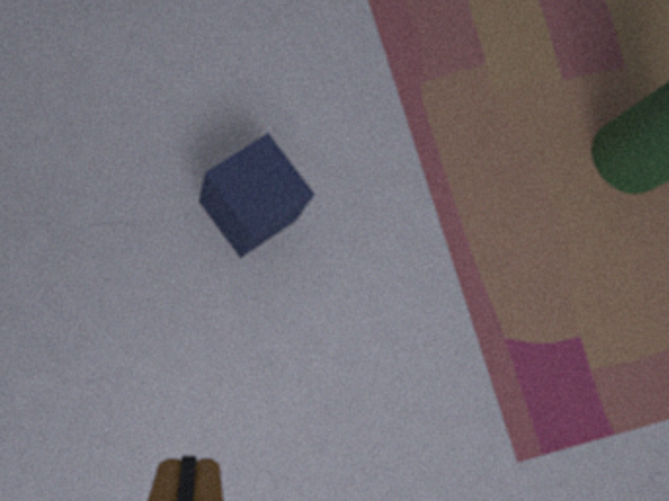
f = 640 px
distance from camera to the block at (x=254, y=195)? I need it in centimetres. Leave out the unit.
22.4
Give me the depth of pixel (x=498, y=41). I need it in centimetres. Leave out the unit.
30.9
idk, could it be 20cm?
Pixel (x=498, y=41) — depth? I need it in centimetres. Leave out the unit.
30.9
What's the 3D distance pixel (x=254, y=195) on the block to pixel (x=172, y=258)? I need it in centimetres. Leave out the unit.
4.2
